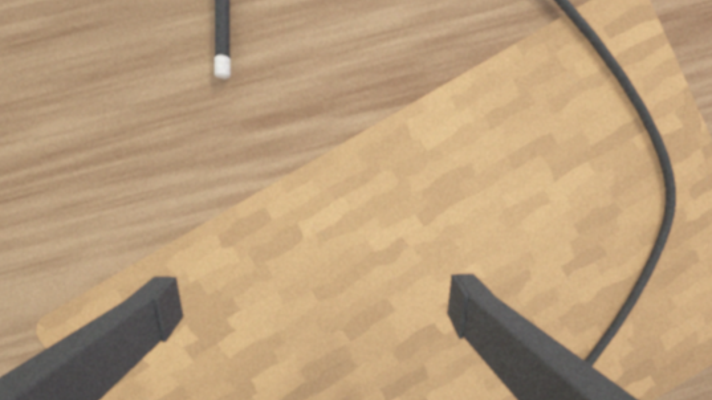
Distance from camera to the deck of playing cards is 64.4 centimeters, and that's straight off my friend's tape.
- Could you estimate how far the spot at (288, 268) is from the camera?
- 19.2 centimeters.
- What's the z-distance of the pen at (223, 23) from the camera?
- 17.7 centimeters.
